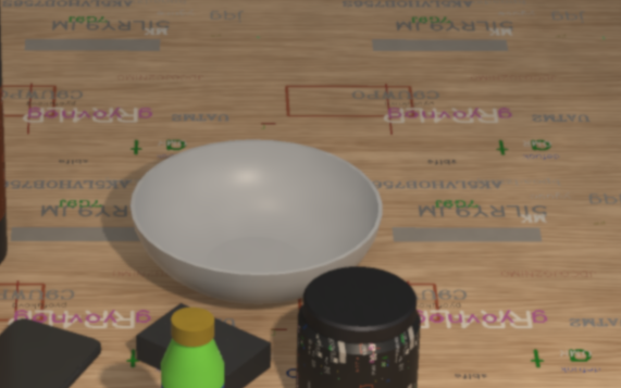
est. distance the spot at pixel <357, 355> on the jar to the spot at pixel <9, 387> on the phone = 0.27 metres
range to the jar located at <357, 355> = 2.32 metres
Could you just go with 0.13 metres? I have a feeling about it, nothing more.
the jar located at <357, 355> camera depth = 2.32 metres
